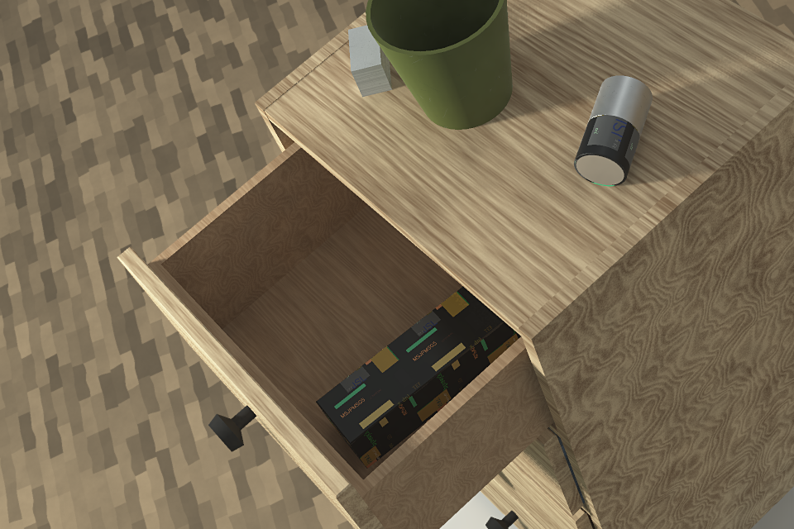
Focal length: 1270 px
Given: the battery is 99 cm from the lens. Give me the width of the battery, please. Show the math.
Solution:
Distance from the camera = 99.0 cm (from the question)
Opposite edges: (588, 122), (639, 139)
Size in the image = sqrt((639 - 588)**2 + (139 - 122)**2) = 54 px
Real size = distance from the camera * size in the image / focal length = 99.0 * 54 / 1270 = 4.2 cm
